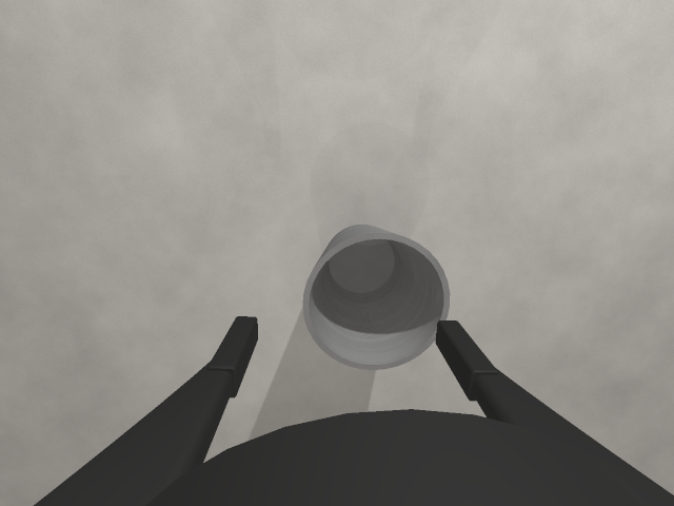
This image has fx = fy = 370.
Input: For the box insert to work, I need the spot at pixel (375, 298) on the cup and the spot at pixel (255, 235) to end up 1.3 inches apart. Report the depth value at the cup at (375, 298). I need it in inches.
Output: 9.5 inches
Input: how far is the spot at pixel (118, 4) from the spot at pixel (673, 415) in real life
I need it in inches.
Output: 19 inches
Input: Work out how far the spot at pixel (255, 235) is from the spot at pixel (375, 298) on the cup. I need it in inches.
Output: 3.5 inches
